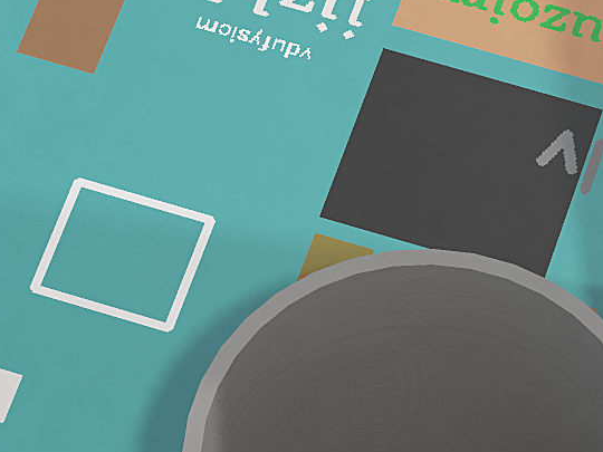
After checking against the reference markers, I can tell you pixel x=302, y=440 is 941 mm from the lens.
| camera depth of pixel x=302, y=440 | 941 mm |
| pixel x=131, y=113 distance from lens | 1049 mm |
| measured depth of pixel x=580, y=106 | 1049 mm |
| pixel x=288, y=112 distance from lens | 1049 mm |
